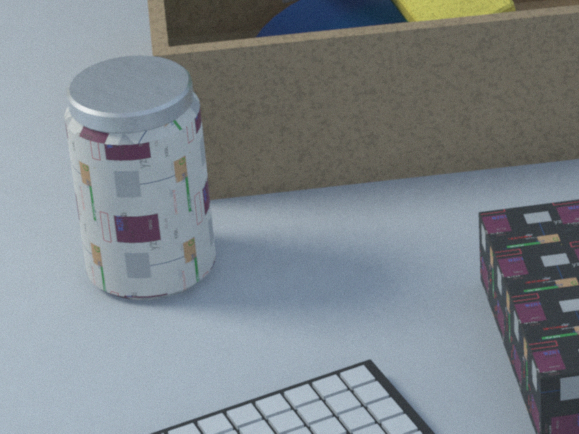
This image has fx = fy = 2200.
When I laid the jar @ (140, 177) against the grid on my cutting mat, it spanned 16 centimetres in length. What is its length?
16 centimetres

